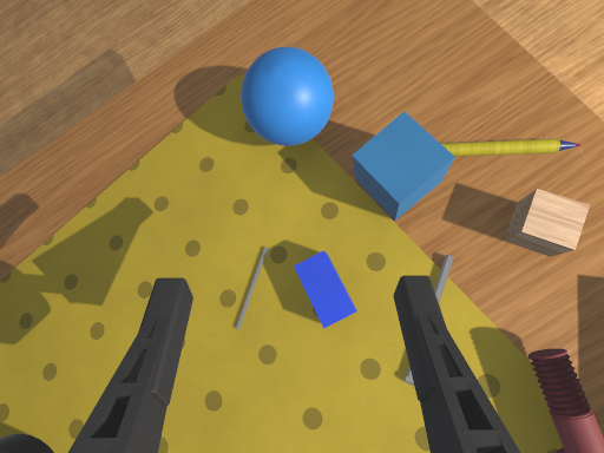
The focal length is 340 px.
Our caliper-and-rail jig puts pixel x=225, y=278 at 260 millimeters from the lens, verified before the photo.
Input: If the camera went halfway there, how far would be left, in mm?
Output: 130 millimeters
